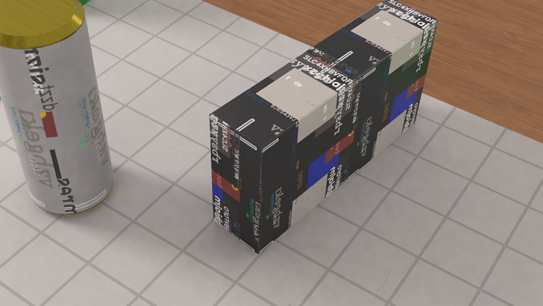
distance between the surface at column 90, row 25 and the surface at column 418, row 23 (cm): 28.1
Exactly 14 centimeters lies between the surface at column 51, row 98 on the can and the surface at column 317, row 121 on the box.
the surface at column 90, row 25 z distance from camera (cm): 58.1
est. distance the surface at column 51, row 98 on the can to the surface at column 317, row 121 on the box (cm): 14
